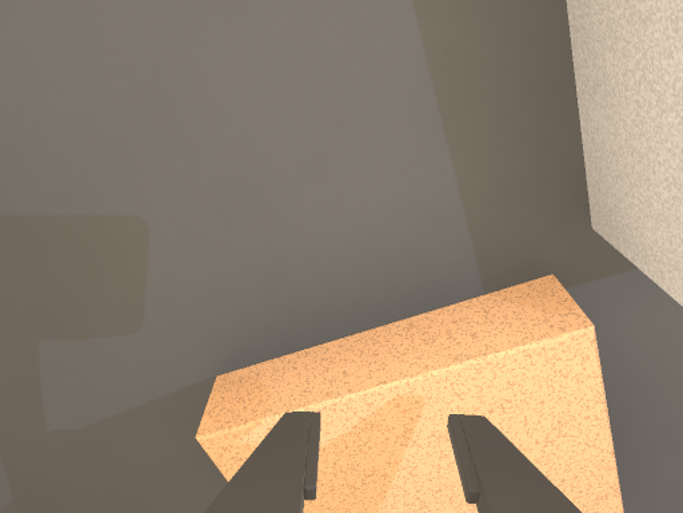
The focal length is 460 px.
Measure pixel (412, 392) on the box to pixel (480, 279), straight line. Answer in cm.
Taking depth into account, pixel (412, 392) on the box and pixel (480, 279) are 4 cm apart.
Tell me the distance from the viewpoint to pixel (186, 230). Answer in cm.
Pixel (186, 230) has a depth from the camera of 13.2 cm.
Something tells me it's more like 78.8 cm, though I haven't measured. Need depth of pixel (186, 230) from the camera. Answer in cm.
The camera sees pixel (186, 230) at a depth of 13.2 cm.
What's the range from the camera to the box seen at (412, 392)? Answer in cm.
Relative to the camera, the box seen at (412, 392) sits at a depth of 12.4 cm.
